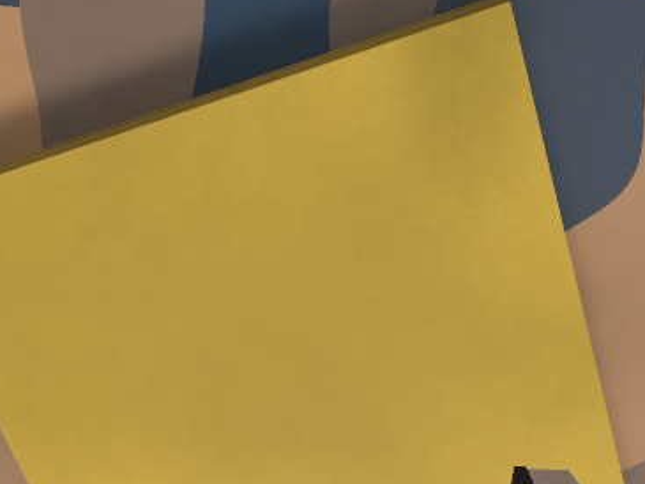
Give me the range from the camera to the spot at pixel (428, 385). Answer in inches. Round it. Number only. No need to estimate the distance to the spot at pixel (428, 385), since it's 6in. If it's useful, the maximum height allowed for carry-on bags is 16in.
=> 6
